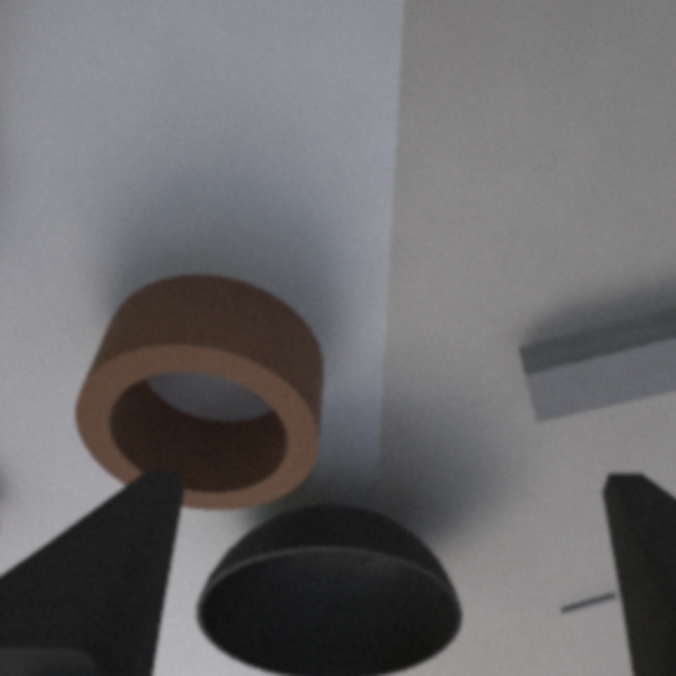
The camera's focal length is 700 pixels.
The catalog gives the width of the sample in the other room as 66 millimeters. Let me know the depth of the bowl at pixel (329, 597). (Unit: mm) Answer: 449
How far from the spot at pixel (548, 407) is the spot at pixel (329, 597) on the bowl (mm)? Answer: 214
